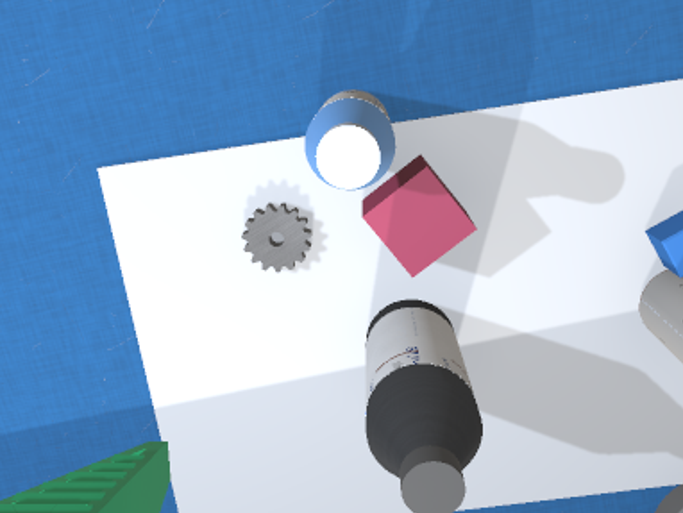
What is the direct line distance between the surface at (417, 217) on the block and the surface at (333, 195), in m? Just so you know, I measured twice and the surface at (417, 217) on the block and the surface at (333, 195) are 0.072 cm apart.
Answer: 0.072 cm can't be right. It looks like about 0.072 m.
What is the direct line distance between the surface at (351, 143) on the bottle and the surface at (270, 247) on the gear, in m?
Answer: 0.16 m
